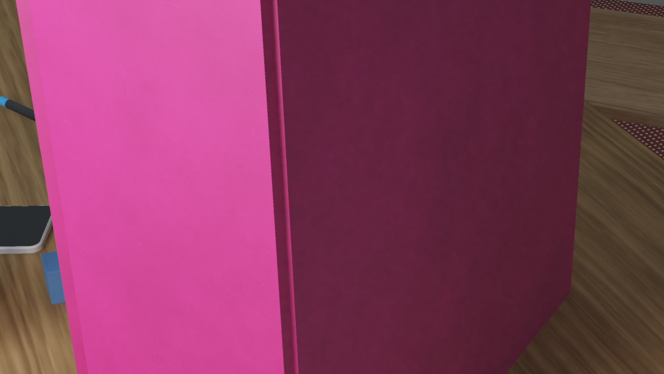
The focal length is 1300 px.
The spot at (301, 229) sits 68.4 cm from the camera.
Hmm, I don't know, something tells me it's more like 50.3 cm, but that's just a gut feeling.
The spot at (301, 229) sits 68.4 cm from the camera.
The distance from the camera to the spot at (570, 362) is 103.1 cm.
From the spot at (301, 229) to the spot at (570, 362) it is 41.9 cm.
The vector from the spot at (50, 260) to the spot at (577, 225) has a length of 48 cm.
